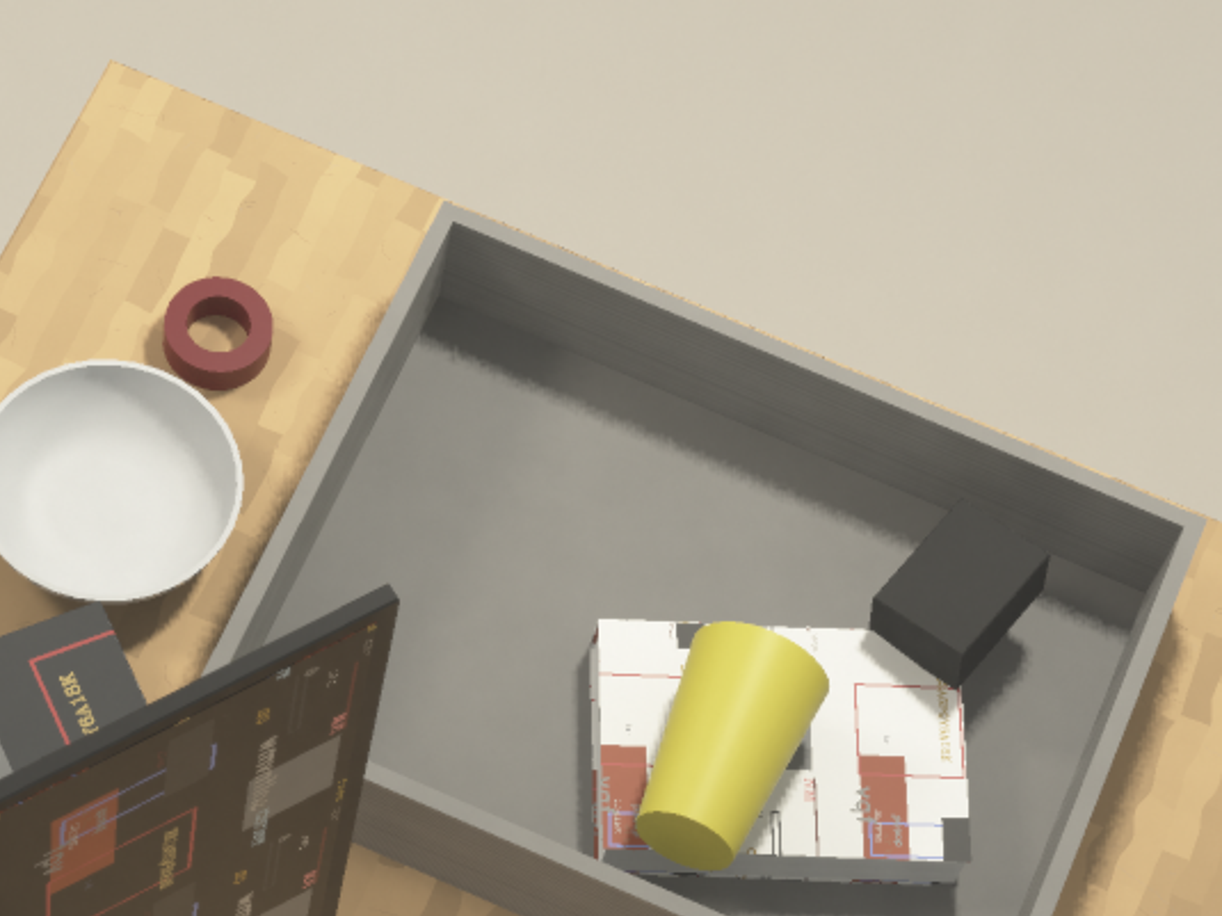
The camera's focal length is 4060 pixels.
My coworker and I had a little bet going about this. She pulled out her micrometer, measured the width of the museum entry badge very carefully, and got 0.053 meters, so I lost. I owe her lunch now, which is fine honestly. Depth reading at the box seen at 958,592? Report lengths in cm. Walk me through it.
Real size ≈ 7.9 cm
Edges: (905, 654), (1013, 530)
Apparent size = √((1013 - 905)² + (654 - 530)²) = 164 px
Distance from the camera = focal length × real size / apparent size = 4060 × 7.9 / 164 = 195.6 cm
